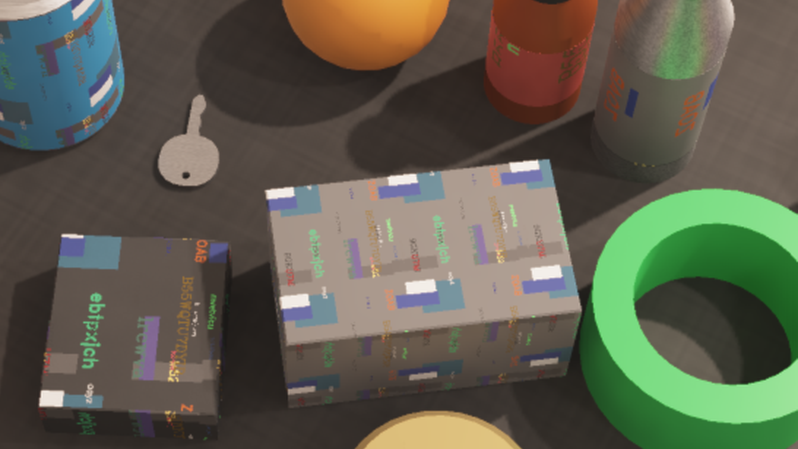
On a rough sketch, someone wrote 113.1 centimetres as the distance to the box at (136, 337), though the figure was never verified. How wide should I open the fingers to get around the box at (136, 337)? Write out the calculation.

Depth ≈ 80.4 cm
Edge pixels: (49, 332), (225, 340)
Apparent size = √((225 - 49)² + (340 - 332)²) = 176 px
Focal length ≈ 1890 px
Physical size = depth · apparent size / focal length = 80.4 · 176 / 1890 = 7.5 cm
